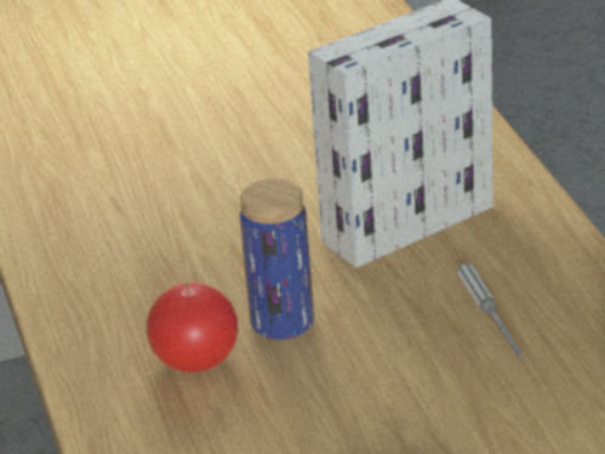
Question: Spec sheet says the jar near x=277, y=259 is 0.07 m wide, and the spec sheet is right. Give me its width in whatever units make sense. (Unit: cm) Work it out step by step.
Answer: True span ≈ 7.0 cm (from the question)
So the width is 7.0 cm.
